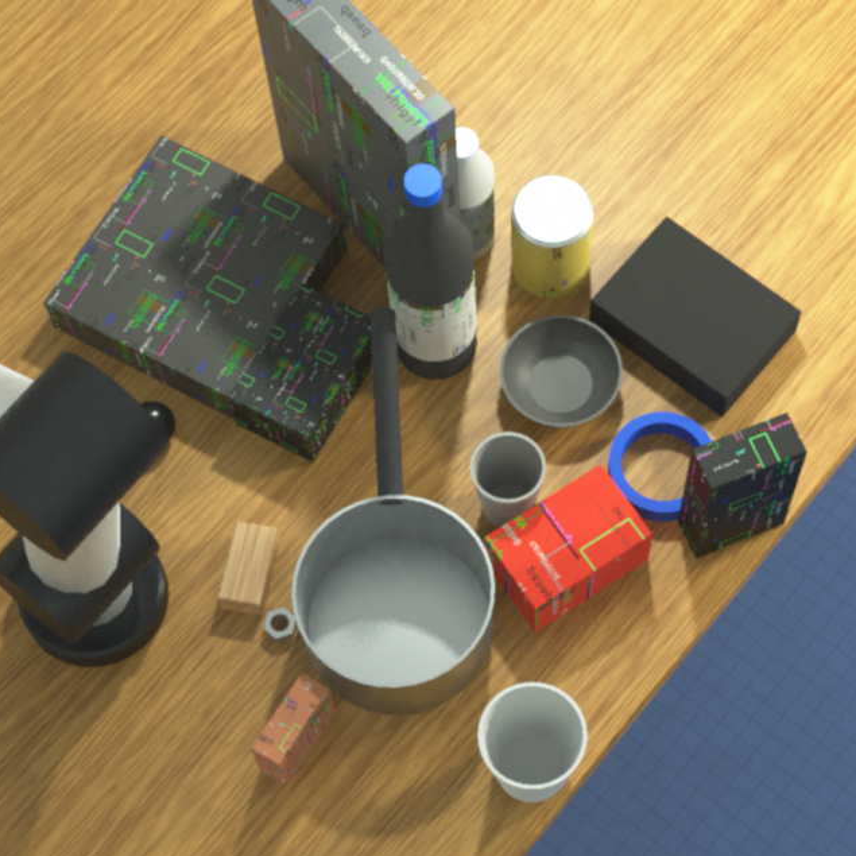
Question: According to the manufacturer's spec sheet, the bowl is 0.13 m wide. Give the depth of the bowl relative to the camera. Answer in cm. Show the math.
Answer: Physical size = 13.0 cm, as given
Edges: (500, 371), (622, 371)
Size in the image = 622 - 500 = 122 px
Focal length ≈ 2130 px
Distance from the camera = focal length * physical size / size in the image = 2130 * 13.0 / 122 = 227.0 cm
